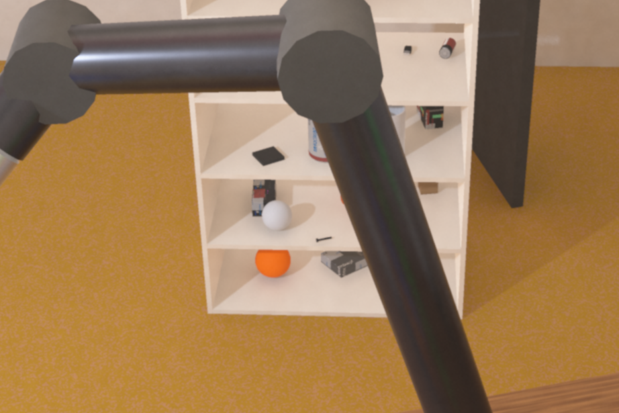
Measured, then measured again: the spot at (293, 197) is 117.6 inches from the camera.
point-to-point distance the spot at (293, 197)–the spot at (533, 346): 25.4 inches
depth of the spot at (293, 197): 117.6 inches
